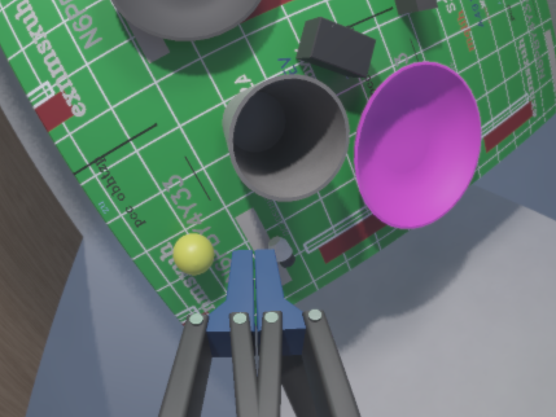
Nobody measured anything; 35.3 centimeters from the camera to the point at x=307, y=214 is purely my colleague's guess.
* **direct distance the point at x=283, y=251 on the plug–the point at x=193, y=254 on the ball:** 9.4 centimeters
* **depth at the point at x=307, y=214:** 39.2 centimeters
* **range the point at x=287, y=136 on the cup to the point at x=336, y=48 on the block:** 9.4 centimeters
